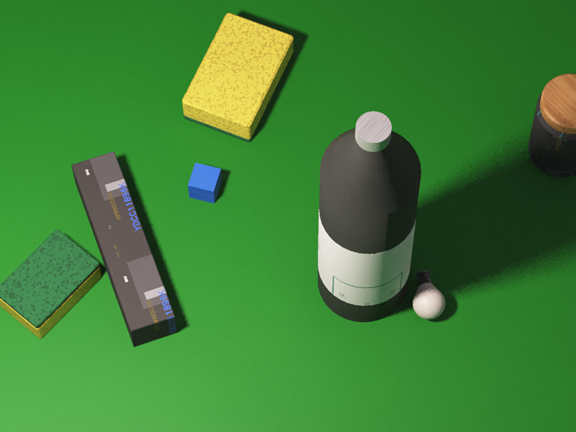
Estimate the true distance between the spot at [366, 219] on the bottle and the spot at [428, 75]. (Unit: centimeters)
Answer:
Roughly 36 centimetres.
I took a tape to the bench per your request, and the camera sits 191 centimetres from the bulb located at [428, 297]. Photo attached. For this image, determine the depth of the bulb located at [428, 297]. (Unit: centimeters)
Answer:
191 centimetres.
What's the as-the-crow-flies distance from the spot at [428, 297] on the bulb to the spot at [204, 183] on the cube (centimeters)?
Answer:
Roughly 25 centimetres.
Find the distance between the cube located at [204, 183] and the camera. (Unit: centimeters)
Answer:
Roughly 197 centimetres.
